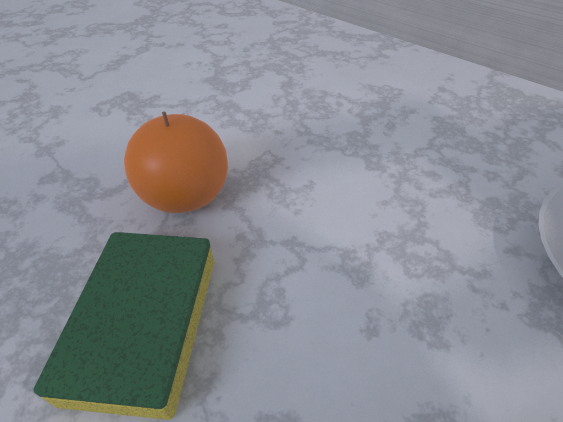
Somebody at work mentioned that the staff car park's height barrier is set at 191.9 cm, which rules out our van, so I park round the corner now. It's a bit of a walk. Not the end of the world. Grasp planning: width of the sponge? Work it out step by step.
Distance ~ 21.6 cm
Opposite edges: (73, 308), (194, 339)
Span in pixels = sqrt((194 - 73)**2 + (339 - 308)**2) = 125 px
Focal length ~ 390 px
Physical span = distance * span in pixels / focal length = 21.6 * 125 / 390 = 6.9 cm
